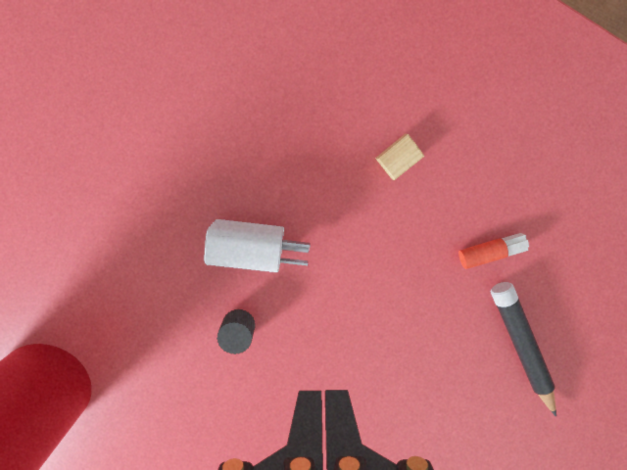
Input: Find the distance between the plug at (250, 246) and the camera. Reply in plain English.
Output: 0.273 m from the camera.
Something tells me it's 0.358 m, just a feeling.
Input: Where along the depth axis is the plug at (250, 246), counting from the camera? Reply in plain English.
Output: 0.273 m from the camera.
